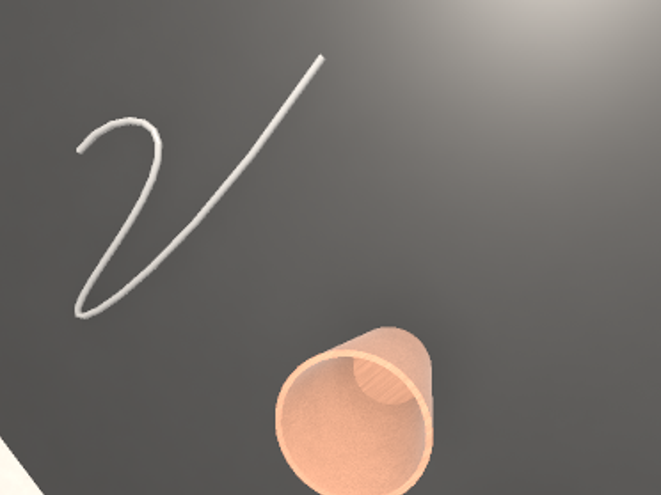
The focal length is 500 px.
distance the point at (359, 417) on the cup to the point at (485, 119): 18.2 cm
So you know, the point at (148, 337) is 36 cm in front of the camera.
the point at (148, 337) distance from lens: 36 cm
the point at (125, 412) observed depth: 37.2 cm
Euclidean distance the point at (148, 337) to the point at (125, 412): 6.2 cm
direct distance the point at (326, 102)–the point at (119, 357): 23 cm
